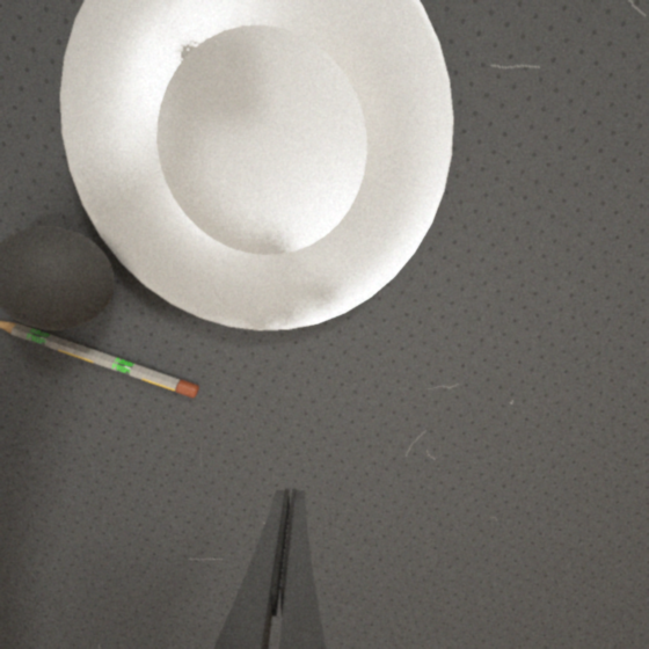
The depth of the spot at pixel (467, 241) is 0.229 m.
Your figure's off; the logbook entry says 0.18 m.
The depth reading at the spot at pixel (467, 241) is 0.18 m.
